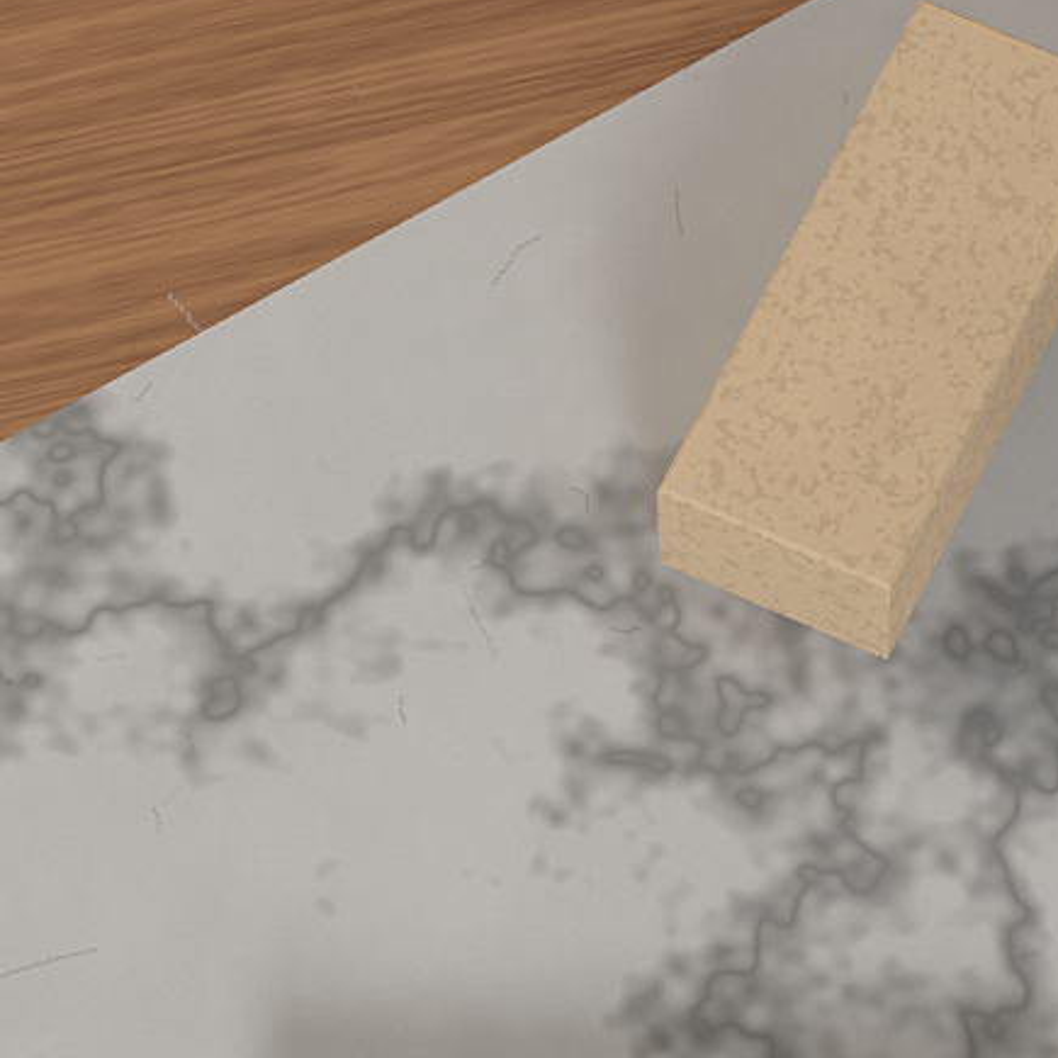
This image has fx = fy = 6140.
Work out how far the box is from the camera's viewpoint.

104.4 centimetres

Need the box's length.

10.9 centimetres

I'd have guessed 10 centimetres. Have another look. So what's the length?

10.9 centimetres

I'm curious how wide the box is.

4.7 centimetres

